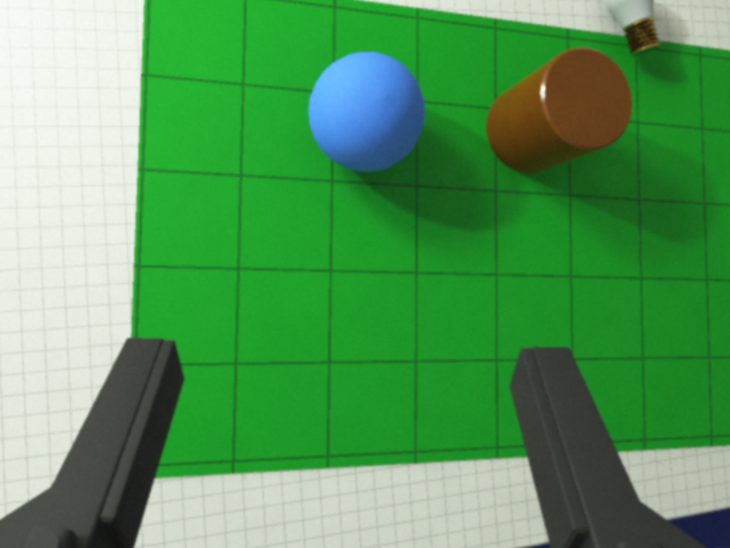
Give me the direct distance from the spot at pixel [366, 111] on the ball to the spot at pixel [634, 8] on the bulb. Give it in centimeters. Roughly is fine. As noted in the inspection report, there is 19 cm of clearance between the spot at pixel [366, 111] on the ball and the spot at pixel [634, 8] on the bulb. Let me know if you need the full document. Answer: 19 cm.
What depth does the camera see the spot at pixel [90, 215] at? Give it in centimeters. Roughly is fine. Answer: 27 cm.
